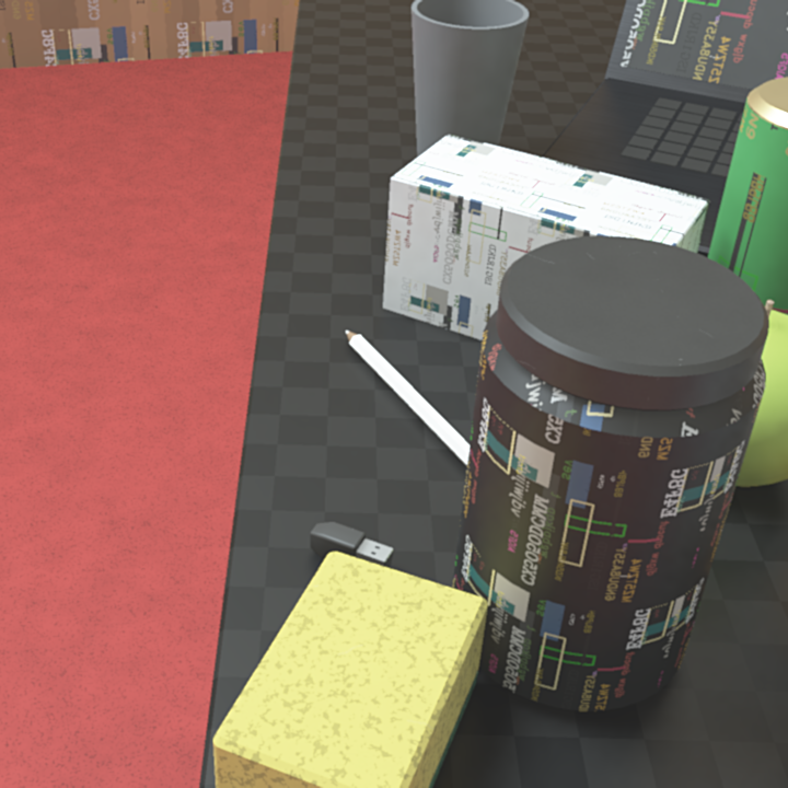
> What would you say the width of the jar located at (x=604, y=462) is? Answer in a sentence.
Width-wise, the jar located at (x=604, y=462) comes in at 80 mm.
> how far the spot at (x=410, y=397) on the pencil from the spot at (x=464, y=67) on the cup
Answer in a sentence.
From the spot at (x=410, y=397) on the pencil to the spot at (x=464, y=67) on the cup it is 249 mm.
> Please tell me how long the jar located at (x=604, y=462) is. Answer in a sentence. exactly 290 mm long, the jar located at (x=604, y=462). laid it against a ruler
The overall length of the jar located at (x=604, y=462) works out to 290 mm.
